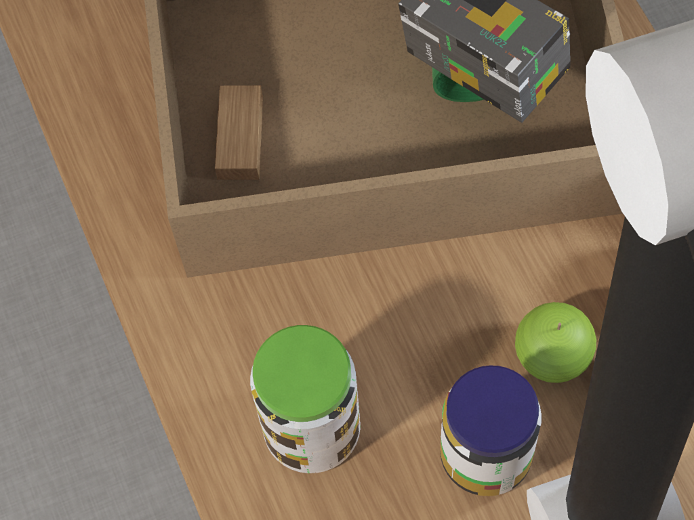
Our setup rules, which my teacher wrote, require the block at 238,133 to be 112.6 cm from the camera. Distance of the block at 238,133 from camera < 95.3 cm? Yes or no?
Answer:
No.
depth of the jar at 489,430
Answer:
Maybe 119.8 cm.
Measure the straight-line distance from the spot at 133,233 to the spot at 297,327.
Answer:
About 26.1 cm.
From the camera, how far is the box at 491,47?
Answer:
Maybe 128.3 cm.
